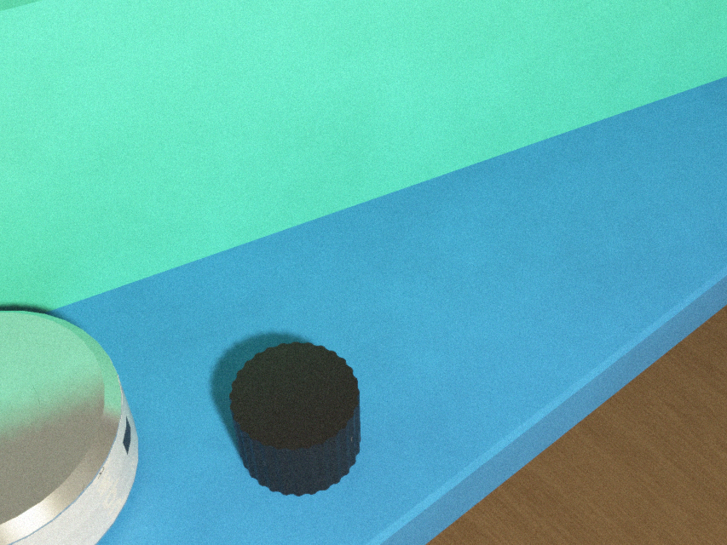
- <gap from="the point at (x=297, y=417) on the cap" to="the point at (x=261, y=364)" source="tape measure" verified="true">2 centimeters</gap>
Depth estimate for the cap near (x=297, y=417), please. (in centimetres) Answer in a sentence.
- The camera is 25 centimeters from the cap near (x=297, y=417).
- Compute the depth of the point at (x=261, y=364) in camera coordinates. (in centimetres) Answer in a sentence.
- The depth is 26 centimeters.
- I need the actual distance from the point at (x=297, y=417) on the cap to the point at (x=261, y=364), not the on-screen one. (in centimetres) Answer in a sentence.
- I get 2 centimeters.
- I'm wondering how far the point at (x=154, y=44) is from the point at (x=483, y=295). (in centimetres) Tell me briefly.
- Straight line: 13 centimeters.
